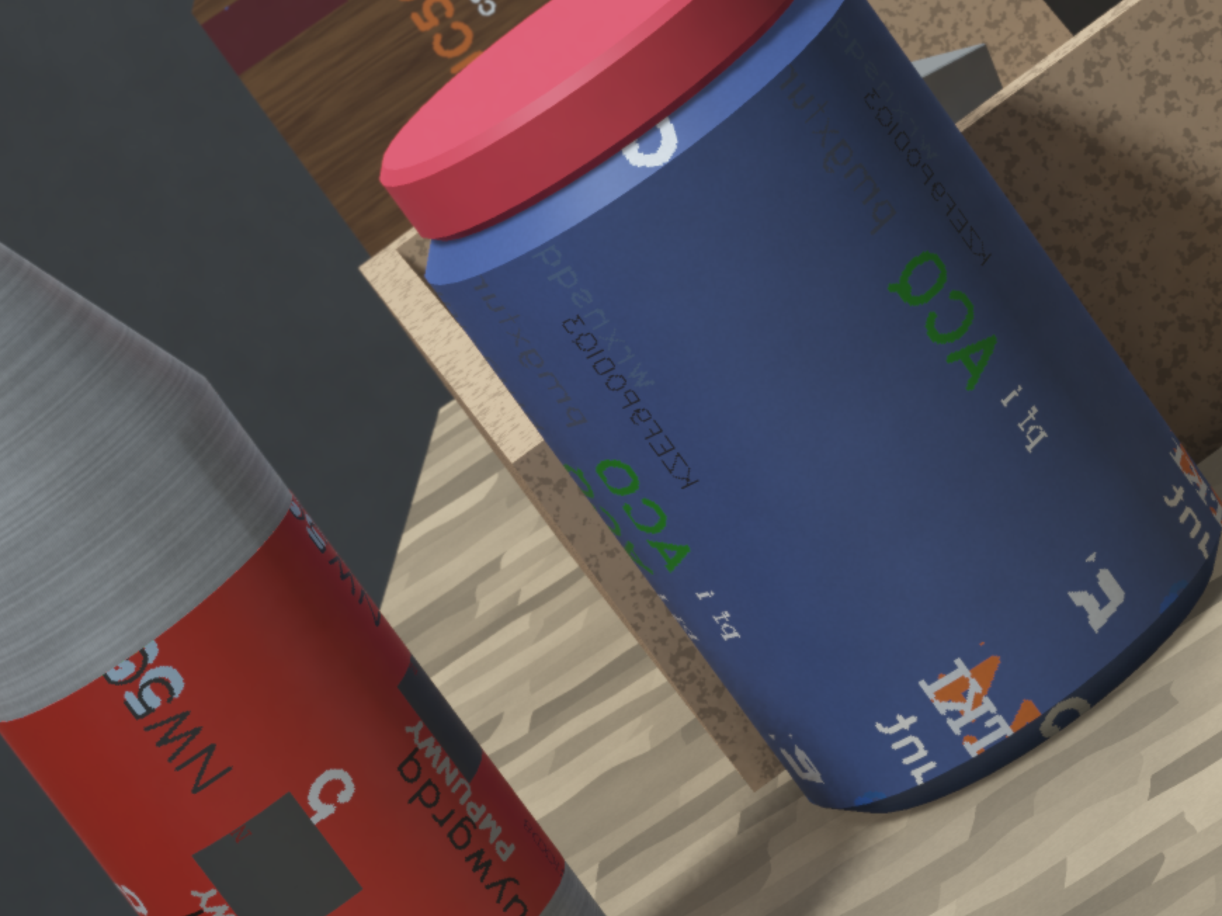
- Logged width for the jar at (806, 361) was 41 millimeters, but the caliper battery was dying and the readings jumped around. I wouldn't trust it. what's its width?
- 87 millimeters
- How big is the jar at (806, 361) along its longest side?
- 154 millimeters
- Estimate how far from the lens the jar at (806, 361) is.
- 1087 millimeters
